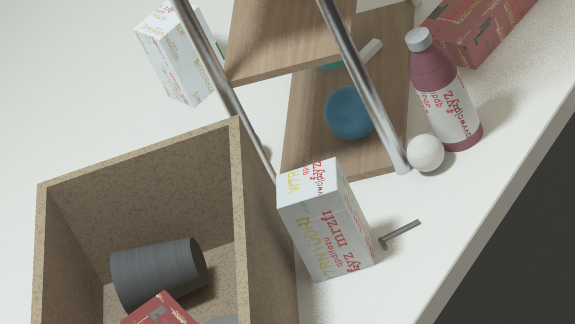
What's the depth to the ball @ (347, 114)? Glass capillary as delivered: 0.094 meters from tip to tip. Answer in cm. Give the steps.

Physical size ≈ 5.3 cm
Edge pixels: (326, 123), (364, 106)
Apparent size = sqrt((364 - 326)^2 + (123 - 106)^2) = 42 px
Focal length ≈ 2580 px
Distance from the camera = focal length * physical size / apparent size = 2580 * 5.3 / 42 = 325.6 cm
